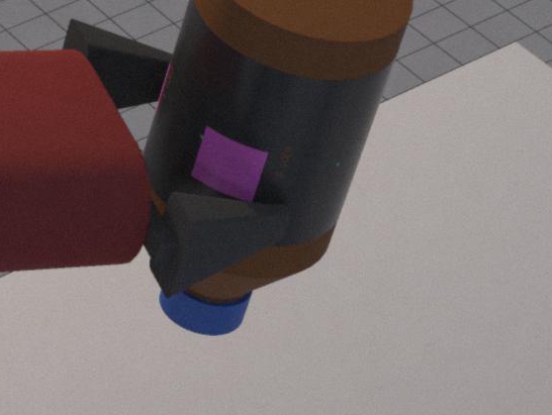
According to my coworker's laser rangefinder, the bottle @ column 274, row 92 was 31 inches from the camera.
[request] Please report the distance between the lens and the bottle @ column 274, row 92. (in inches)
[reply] 31 inches.
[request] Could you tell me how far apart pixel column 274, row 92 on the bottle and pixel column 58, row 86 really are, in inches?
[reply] Approximately 2.4 inches.
